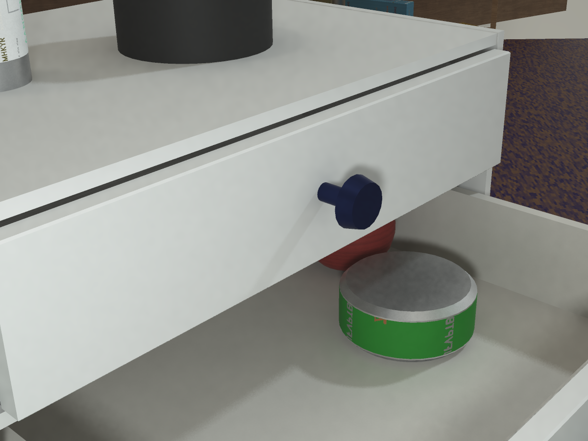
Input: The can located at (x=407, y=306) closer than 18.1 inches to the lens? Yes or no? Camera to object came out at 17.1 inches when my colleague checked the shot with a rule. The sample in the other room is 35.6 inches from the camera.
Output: Yes.
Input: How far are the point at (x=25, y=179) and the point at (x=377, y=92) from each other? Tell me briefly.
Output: 7 inches
